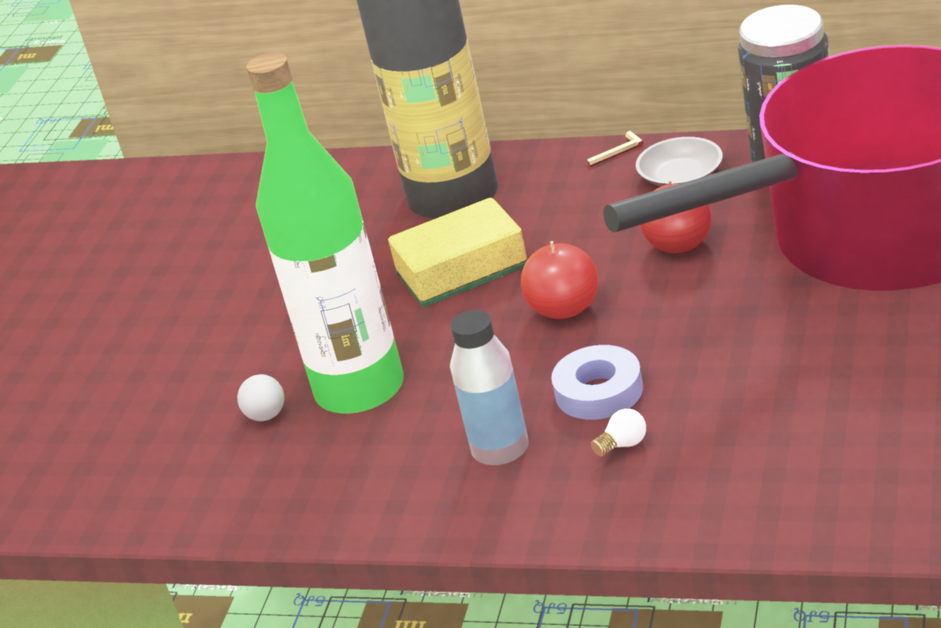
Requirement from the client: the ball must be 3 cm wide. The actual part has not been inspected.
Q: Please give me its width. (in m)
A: 0.04
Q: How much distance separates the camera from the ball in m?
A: 1.47
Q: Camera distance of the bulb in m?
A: 1.36
